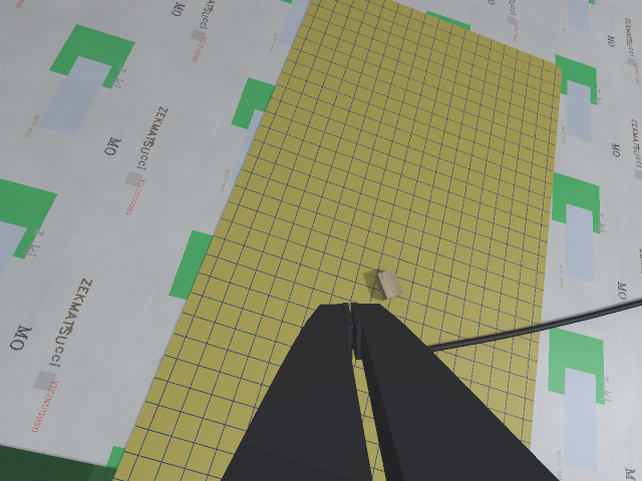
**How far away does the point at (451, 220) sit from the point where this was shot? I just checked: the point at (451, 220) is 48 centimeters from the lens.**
48 centimeters

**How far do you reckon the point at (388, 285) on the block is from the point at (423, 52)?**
Approximately 35.5 centimeters

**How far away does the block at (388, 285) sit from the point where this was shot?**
Approximately 42.5 centimeters

